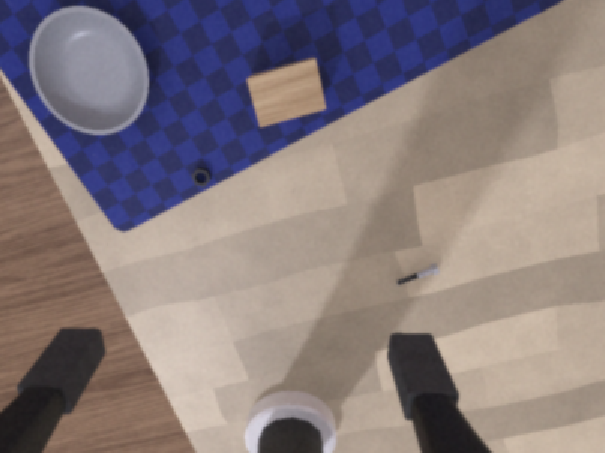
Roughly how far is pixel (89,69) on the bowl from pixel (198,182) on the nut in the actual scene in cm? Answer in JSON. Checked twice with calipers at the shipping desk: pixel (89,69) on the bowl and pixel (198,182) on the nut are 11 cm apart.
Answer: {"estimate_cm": 11}
